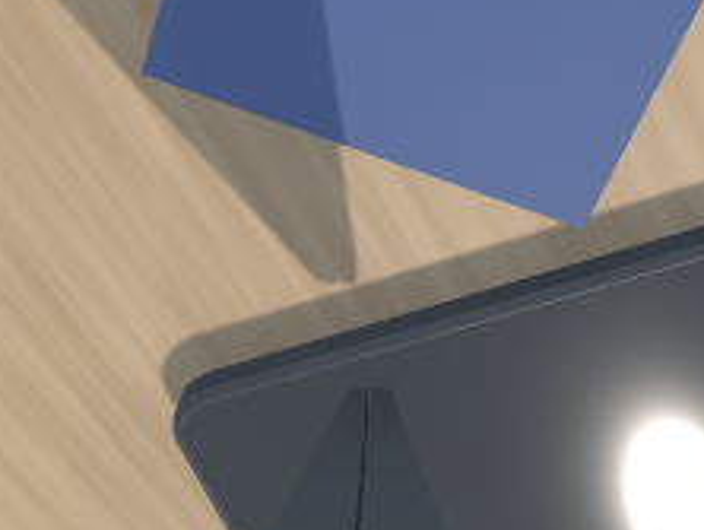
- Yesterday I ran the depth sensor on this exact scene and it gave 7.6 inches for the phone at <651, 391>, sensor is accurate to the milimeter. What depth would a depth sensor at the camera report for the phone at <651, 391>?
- 7.6 inches
